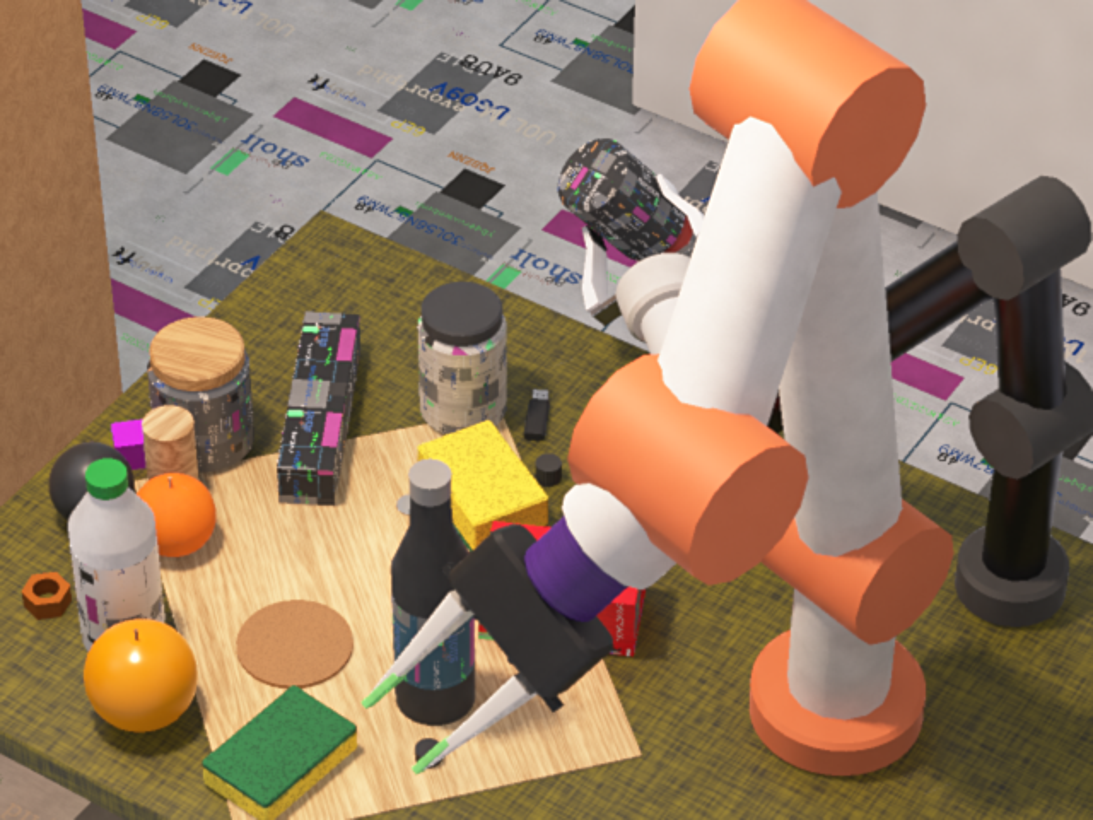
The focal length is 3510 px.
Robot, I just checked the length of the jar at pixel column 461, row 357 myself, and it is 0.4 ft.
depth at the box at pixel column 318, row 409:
9.4 ft.
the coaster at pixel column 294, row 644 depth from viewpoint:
8.9 ft.
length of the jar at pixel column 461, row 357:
0.4 ft.
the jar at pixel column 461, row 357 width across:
0.2 ft.
